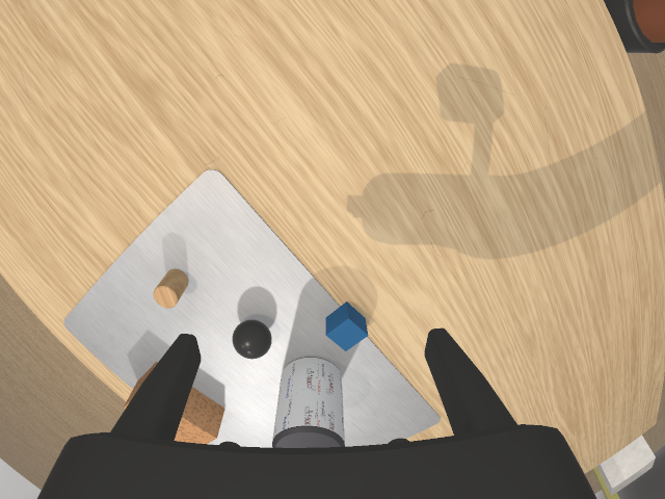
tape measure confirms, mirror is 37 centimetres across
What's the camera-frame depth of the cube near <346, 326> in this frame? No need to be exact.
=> About 35 centimetres
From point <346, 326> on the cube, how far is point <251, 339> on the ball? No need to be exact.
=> About 10 centimetres
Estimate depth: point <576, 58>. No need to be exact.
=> About 27 centimetres
